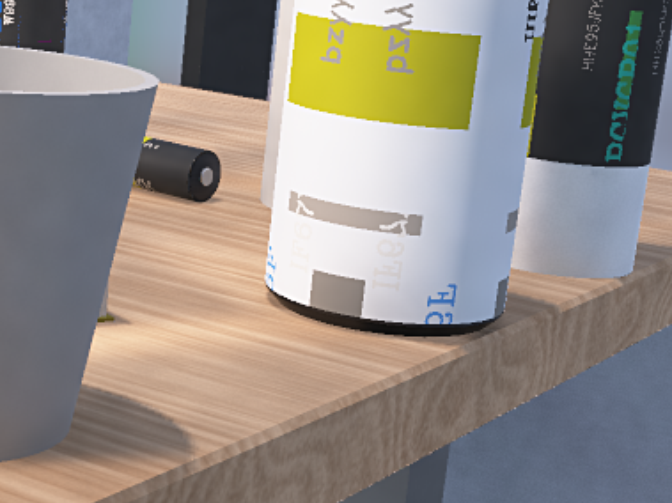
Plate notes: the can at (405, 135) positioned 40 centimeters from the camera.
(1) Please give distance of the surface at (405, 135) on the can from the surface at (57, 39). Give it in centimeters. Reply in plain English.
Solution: Straight line: 20.5 centimeters.
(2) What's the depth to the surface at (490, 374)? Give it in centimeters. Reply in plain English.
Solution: The camera is 42.8 centimeters from the surface at (490, 374).
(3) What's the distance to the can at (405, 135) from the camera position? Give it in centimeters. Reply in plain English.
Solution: Based on your figure, 40 centimeters.
